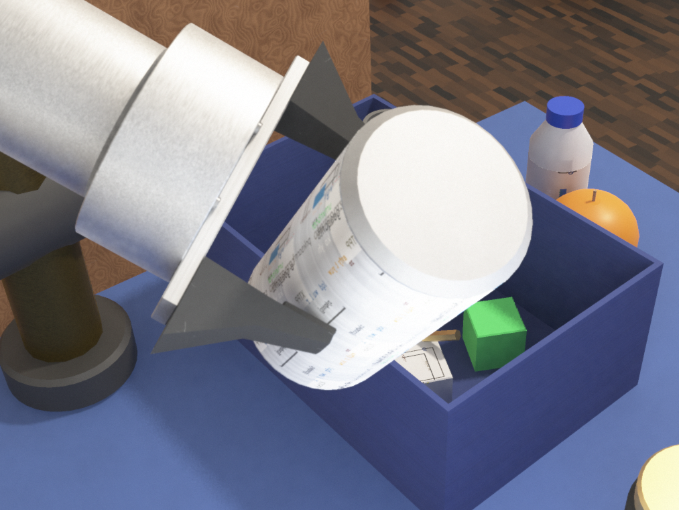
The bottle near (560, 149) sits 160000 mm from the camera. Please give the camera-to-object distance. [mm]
Roughly 850 mm. The 160000 mm figure must have the wrong number or unit.

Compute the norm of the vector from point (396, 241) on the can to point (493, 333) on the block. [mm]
468 mm

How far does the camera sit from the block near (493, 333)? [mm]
758 mm

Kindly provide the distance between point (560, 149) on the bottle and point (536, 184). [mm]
42 mm

